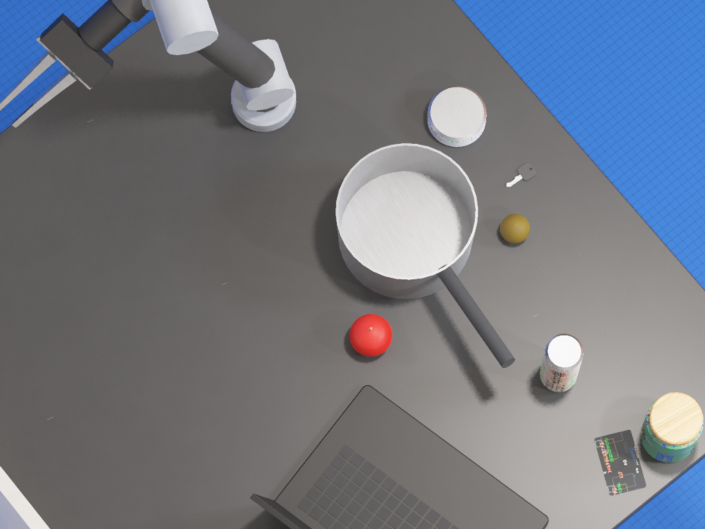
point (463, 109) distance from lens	4.63 m.
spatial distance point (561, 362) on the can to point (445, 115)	0.43 m.
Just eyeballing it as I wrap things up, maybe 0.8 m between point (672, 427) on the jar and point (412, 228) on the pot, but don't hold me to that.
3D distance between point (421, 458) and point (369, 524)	0.12 m.
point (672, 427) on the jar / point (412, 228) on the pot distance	0.49 m.
